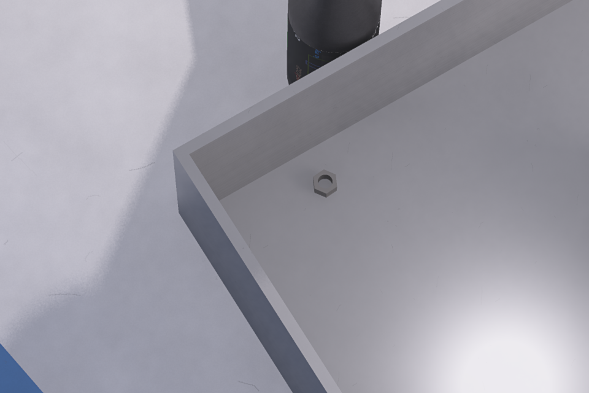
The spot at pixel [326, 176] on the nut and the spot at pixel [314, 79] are 0.12 m apart.
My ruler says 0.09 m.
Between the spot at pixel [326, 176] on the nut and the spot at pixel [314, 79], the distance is 0.09 m.
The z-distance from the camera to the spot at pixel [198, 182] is 1.29 m.
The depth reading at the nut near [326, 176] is 1.39 m.
